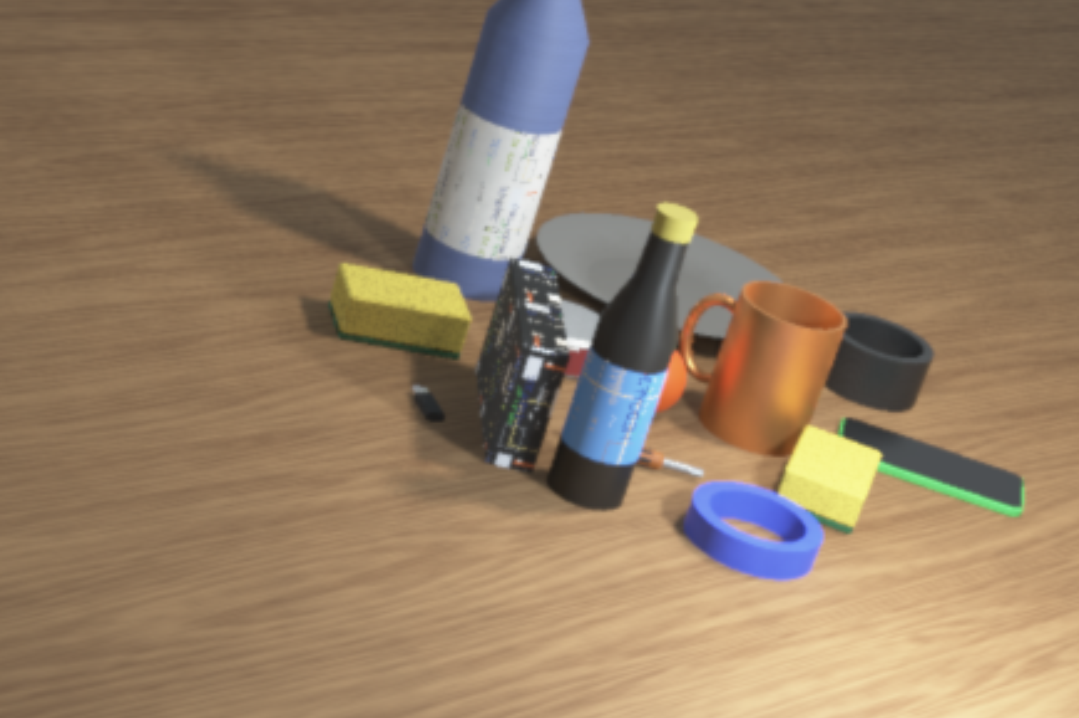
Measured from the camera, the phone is 228 cm away.
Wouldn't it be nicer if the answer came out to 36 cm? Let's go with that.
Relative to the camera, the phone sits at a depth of 228 cm.
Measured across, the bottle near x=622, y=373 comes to 6 cm.
